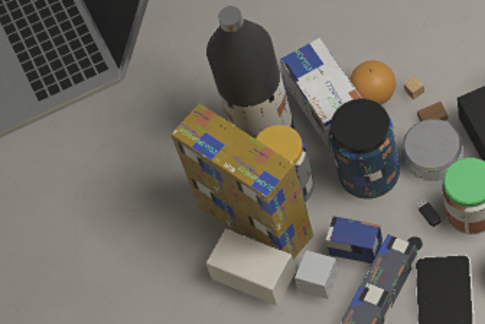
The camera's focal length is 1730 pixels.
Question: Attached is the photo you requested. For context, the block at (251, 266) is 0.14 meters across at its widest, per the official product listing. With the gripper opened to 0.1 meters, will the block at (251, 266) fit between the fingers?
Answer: no

